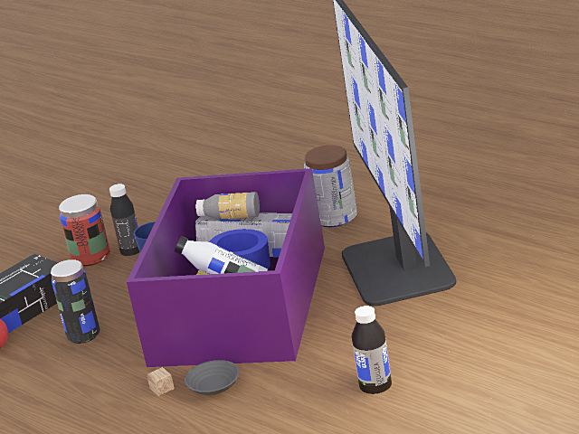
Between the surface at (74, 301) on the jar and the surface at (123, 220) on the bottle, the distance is 0.31 meters.
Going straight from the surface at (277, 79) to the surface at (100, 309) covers 1.06 meters.
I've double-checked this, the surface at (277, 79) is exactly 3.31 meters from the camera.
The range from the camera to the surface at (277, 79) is 3.31 meters.
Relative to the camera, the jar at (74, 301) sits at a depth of 2.34 meters.
